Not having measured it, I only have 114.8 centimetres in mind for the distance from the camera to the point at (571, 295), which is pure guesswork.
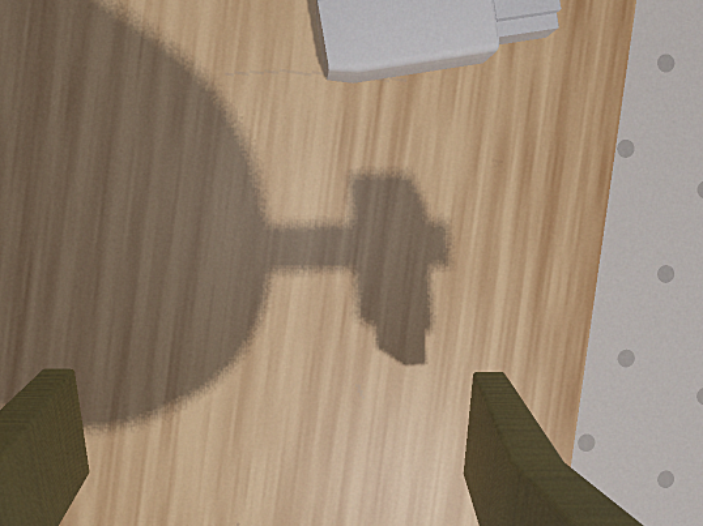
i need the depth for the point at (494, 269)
14.6 centimetres
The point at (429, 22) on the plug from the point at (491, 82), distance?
2.4 centimetres
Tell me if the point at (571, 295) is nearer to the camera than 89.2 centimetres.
yes
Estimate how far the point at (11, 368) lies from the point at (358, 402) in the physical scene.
8 centimetres
